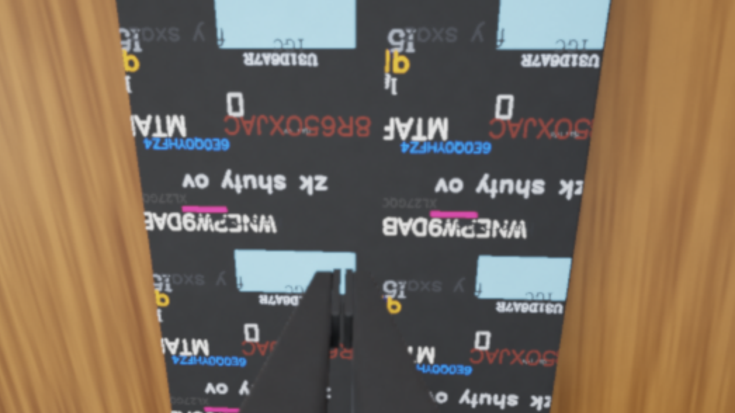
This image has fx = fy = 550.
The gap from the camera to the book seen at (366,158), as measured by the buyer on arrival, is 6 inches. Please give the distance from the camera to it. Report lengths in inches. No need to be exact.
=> No need to estimate: it's 6 inches.
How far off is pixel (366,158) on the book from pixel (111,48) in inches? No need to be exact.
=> Straight line: 3 inches.
